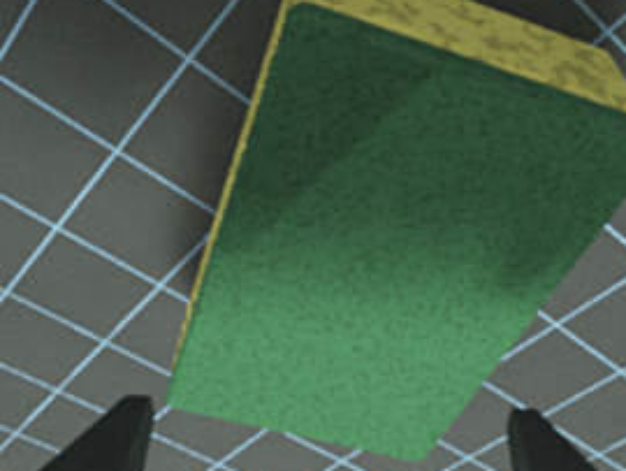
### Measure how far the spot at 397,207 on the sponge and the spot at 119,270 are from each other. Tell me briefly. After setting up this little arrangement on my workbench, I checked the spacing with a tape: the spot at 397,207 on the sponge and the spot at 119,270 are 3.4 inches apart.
Straight line: 3.4 inches.

